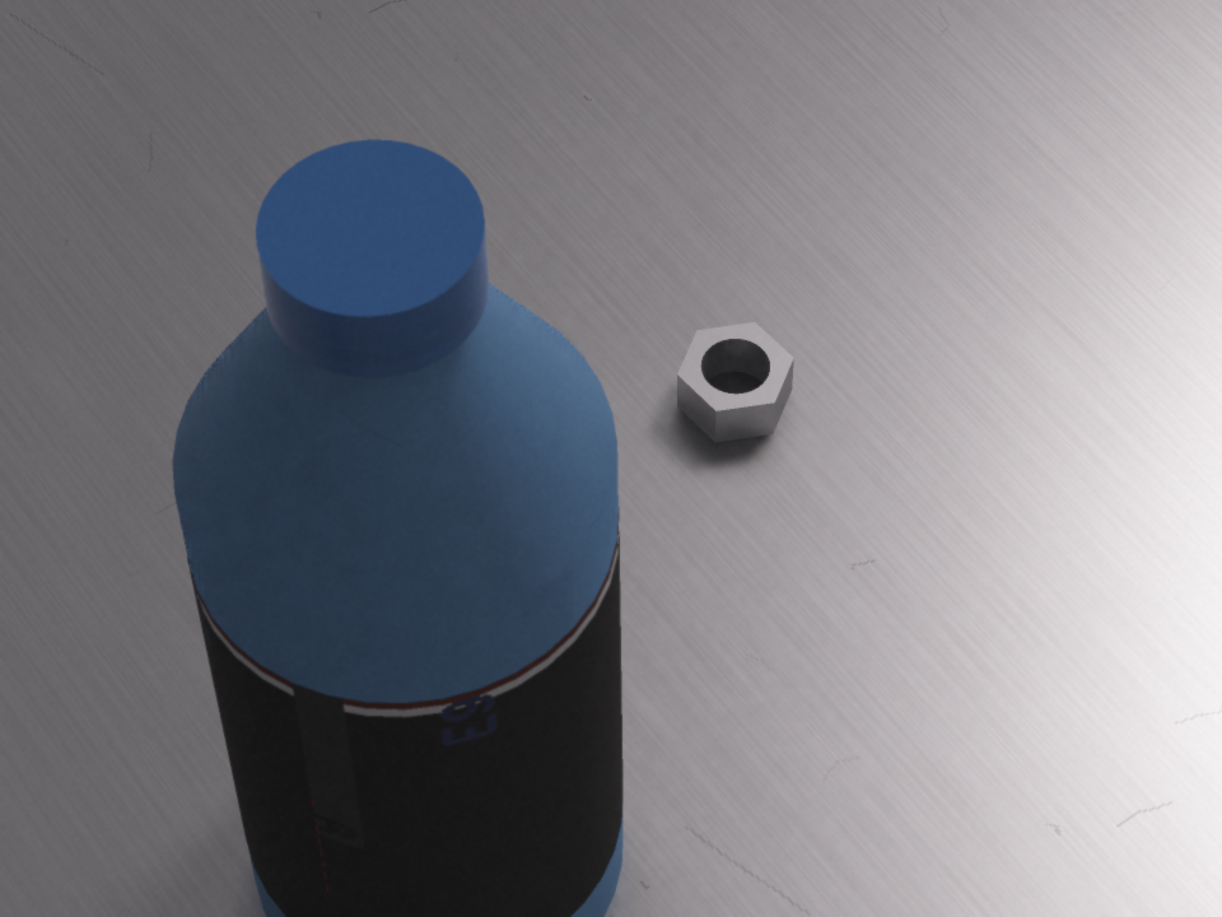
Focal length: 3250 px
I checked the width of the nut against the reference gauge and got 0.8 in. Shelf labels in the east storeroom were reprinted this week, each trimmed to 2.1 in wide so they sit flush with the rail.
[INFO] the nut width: 0.8 in
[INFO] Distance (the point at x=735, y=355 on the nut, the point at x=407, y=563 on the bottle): 6.8 in
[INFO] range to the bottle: 16.5 in
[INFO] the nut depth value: 23 in
